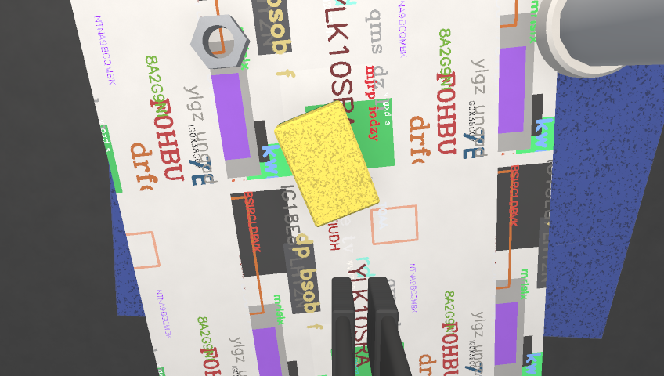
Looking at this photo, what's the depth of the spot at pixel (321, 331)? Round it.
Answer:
approximately 42 cm
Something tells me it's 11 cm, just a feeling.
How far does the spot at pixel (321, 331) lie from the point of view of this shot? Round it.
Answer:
approximately 42 cm
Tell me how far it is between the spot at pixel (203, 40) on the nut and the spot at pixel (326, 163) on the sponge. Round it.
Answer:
approximately 14 cm
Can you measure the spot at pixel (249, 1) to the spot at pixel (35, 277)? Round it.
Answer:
approximately 108 cm
